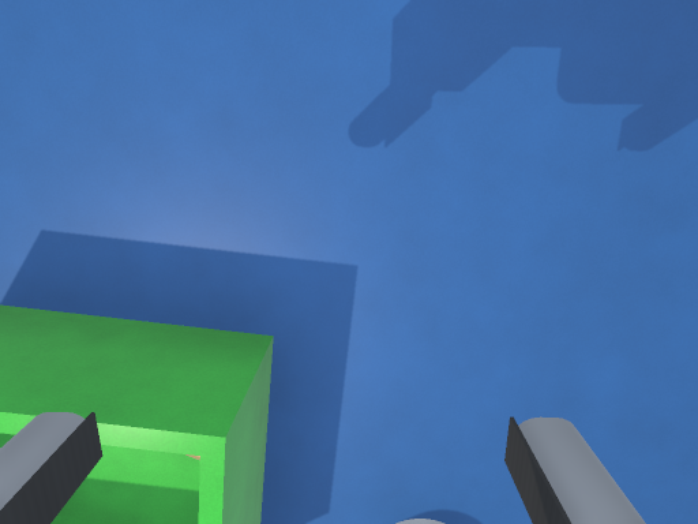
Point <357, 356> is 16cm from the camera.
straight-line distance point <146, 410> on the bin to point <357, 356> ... 7cm
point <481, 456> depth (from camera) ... 17cm
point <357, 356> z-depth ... 16cm
